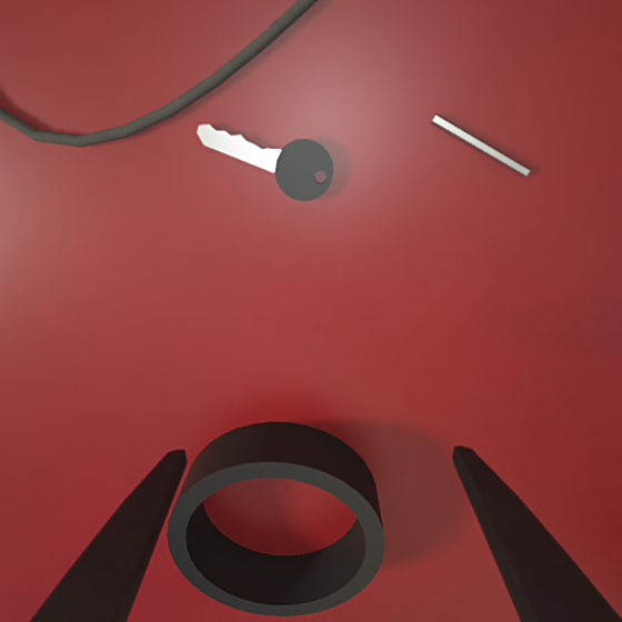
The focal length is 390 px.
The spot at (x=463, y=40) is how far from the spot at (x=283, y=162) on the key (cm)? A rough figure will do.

about 6 centimeters

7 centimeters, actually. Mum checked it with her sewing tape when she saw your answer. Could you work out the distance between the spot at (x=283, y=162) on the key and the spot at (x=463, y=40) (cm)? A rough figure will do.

7 centimeters

